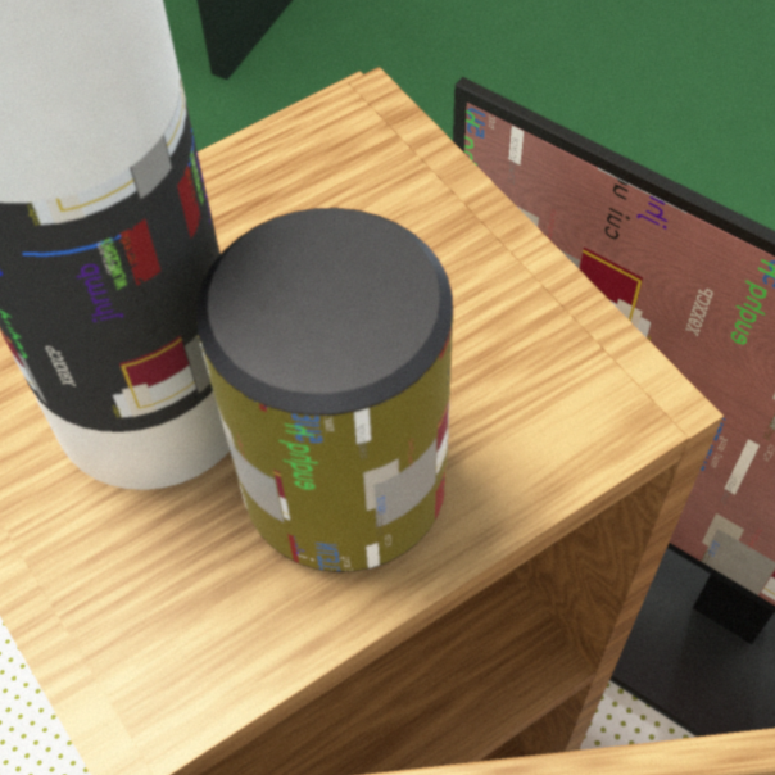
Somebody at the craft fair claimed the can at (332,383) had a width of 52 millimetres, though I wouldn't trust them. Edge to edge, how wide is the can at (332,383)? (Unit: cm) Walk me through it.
Distance from the camera ~ 33.9 cm
Endpoints: (213, 390), (449, 390)
Size in the image = 449 - 213 = 236 px
Focal length ~ 1160 px
Actual size = distance from the camera * size in the image / focal length = 33.9 * 236 / 1160 = 6.9 cm
